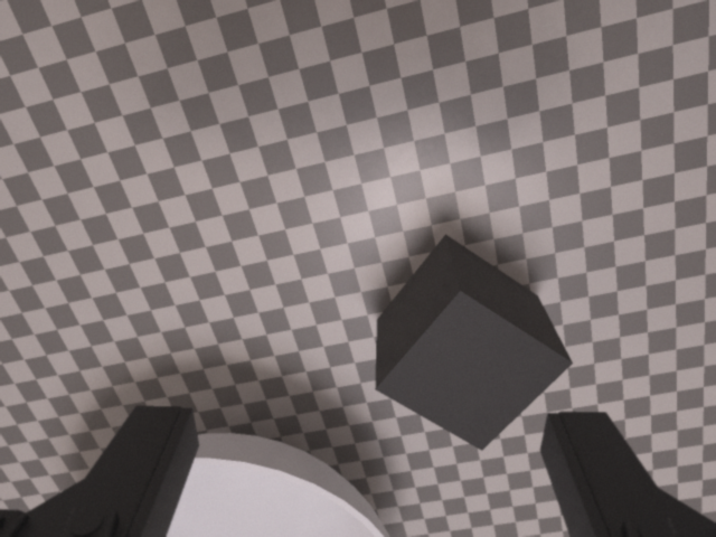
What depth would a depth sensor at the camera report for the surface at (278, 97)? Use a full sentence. The distance between the lens and the surface at (278, 97) is 19.8 cm.
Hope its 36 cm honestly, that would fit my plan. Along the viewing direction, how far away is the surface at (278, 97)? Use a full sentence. Measured from the camera, the surface at (278, 97) is 19.8 cm away.
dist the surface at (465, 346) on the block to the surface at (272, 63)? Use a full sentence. Measured in 3D, the distance from the surface at (465, 346) on the block to the surface at (272, 63) is 11.6 cm.
